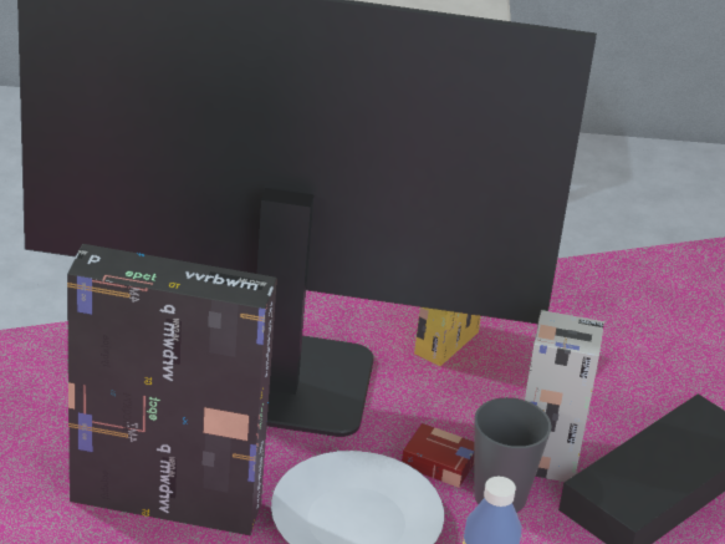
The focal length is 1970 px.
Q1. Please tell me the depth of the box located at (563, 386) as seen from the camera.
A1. Roughly 2.18 metres

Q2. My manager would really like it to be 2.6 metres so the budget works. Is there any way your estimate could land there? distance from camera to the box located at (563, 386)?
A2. Roughly 2.18 metres

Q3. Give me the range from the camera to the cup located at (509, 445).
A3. Roughly 2.23 metres

